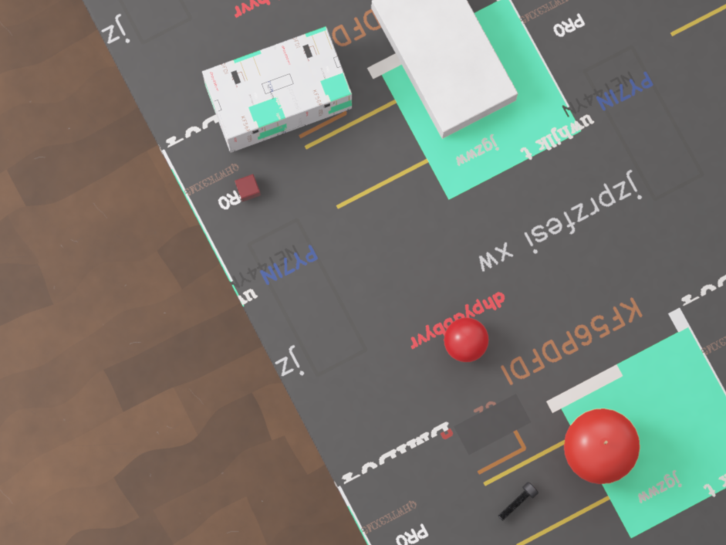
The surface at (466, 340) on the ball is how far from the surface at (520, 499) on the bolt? 0.16 m
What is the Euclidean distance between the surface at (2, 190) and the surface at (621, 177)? Around 0.94 m, point to point.
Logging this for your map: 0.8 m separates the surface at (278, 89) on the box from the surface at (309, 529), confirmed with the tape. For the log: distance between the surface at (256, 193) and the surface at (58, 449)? I get 0.73 m.
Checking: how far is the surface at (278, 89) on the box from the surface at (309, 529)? Straight line: 0.8 m.
